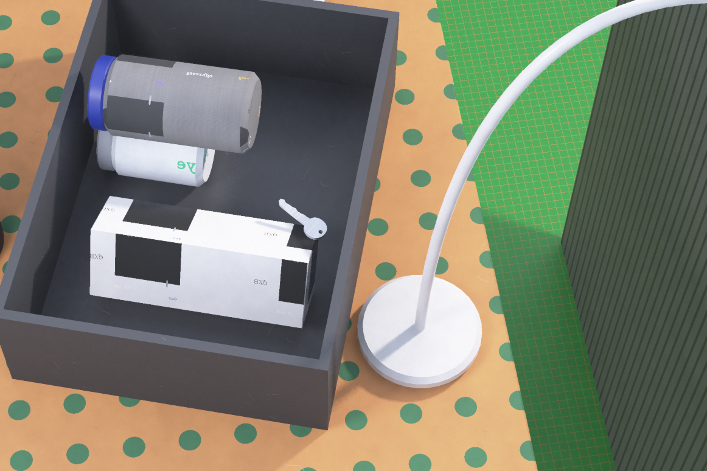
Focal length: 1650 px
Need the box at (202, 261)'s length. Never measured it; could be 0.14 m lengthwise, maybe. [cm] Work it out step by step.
Depth: about 153.0 cm
Edges: (91, 244), (314, 278)
Size in the image = sqrt((314 - 91)^2 + (278 - 244)^2) = 226 px
Physical size = depth * size in the image / focal length = 153.0 * 226 / 1650 = 21.0 cm
